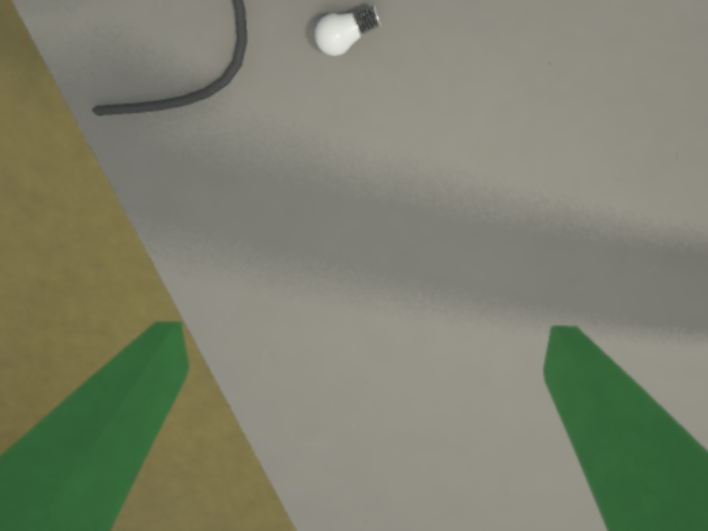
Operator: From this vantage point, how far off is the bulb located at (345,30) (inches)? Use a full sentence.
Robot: The camera sees the bulb located at (345,30) at a depth of 12.2 inches.
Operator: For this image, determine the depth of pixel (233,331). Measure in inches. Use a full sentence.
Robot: Pixel (233,331) has a depth from the camera of 17.5 inches.
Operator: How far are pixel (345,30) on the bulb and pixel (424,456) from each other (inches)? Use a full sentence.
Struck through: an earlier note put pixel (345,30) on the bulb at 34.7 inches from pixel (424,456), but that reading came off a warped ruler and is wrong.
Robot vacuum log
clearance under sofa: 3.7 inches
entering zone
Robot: In the real scene, pixel (345,30) on the bulb and pixel (424,456) are separated by 14.9 inches, point to point.
